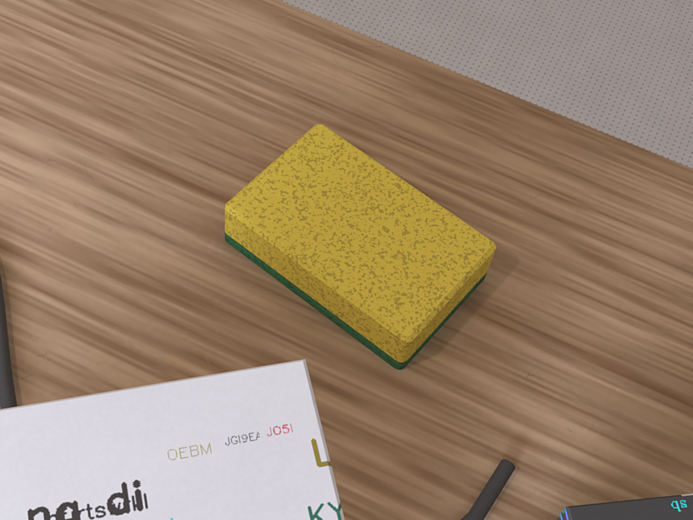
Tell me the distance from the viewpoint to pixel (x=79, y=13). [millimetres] approx. 609 millimetres
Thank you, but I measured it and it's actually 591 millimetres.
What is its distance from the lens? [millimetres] 591 millimetres
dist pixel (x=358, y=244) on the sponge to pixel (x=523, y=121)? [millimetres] approx. 138 millimetres
